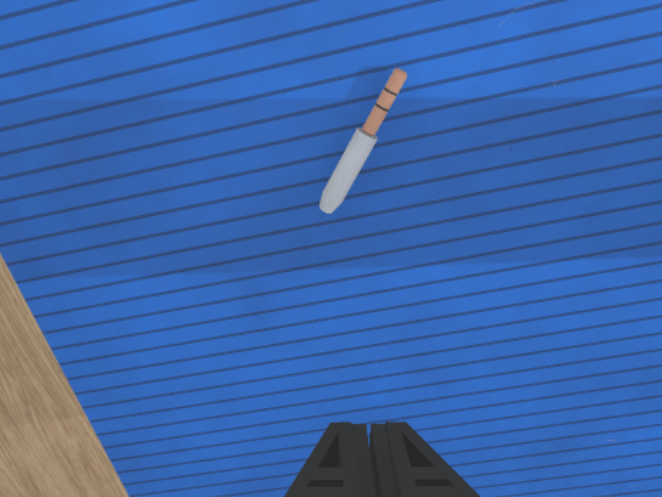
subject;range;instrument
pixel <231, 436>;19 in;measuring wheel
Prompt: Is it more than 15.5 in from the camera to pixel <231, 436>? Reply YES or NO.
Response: YES

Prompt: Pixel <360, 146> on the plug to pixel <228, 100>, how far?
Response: 3.4 in

